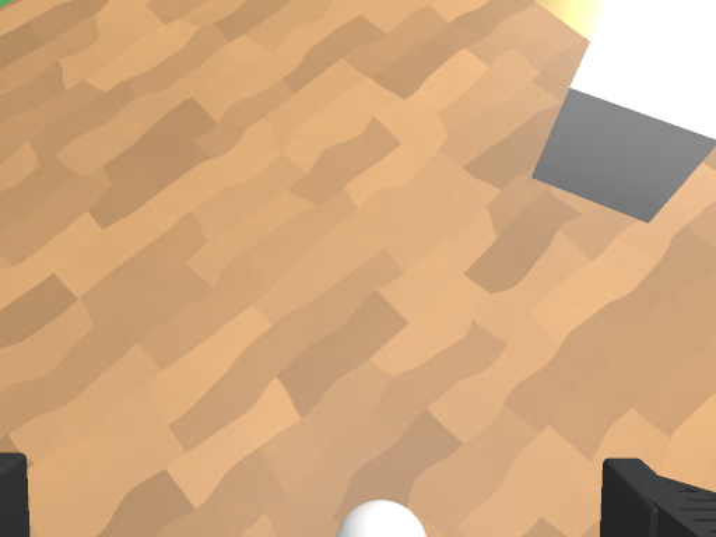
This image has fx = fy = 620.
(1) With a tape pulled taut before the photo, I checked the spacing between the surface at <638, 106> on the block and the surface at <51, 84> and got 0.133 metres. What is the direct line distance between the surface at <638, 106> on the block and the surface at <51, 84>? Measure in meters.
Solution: 0.133 metres.
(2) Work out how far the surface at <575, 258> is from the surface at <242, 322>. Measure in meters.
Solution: 0.07 metres.
